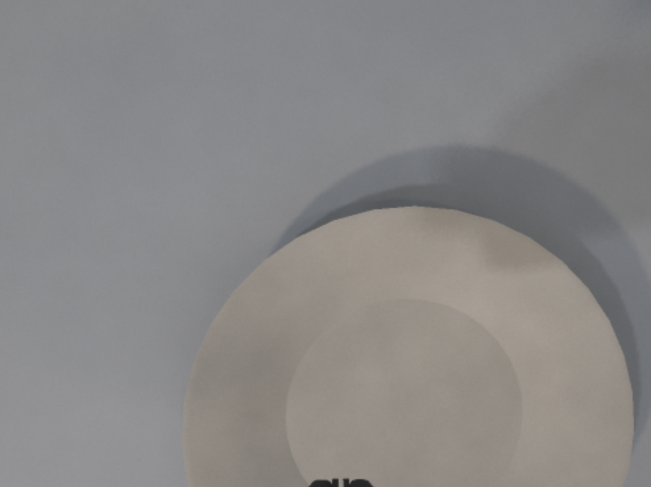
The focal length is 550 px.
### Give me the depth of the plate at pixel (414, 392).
246 mm.

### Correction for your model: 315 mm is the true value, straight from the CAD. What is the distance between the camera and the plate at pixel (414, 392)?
315 mm.

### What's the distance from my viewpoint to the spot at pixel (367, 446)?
317 mm.

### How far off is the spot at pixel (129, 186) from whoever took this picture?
312 mm.

